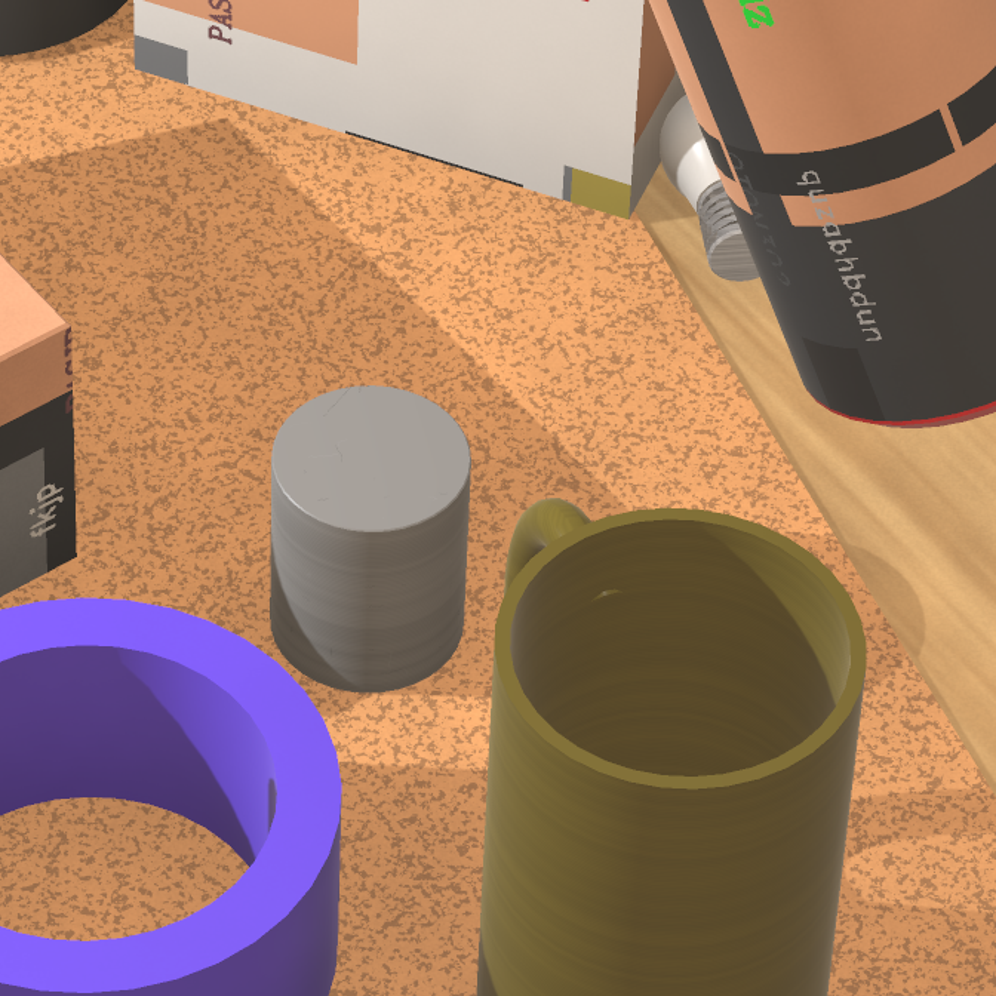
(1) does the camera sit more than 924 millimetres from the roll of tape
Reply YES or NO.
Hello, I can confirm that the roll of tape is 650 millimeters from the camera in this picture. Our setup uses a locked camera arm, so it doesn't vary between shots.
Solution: NO
